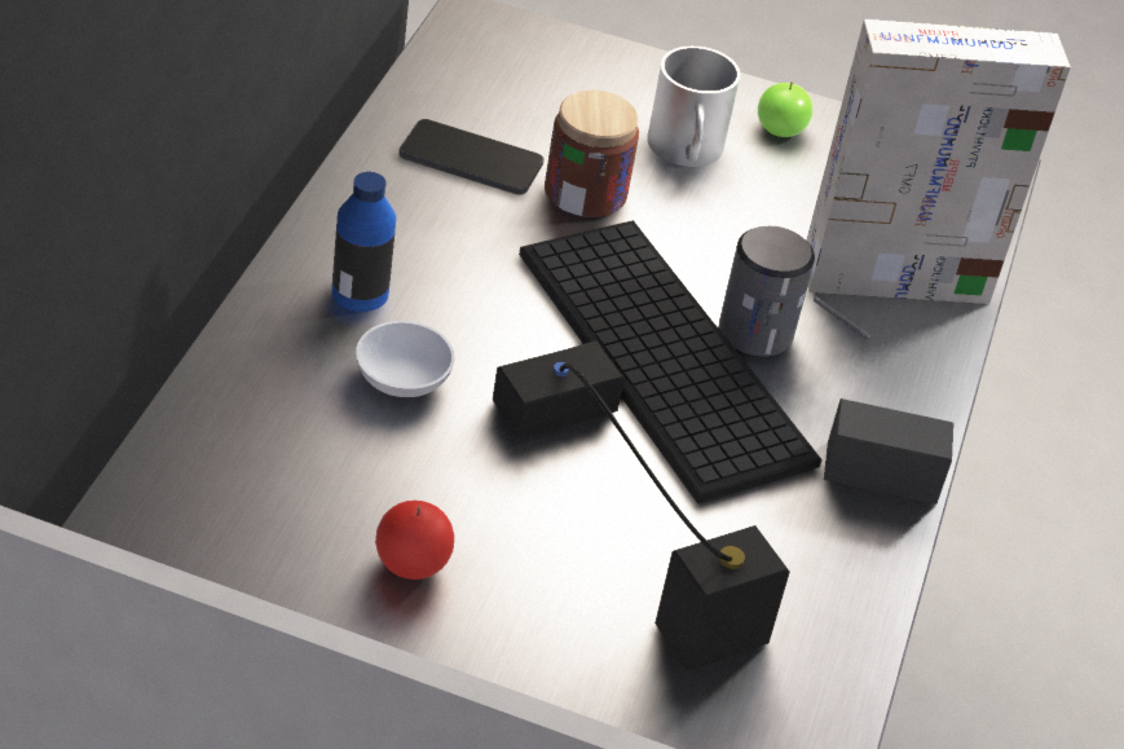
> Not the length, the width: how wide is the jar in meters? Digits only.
0.09
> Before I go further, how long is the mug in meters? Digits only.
0.13
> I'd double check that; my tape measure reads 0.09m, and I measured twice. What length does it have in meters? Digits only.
0.09
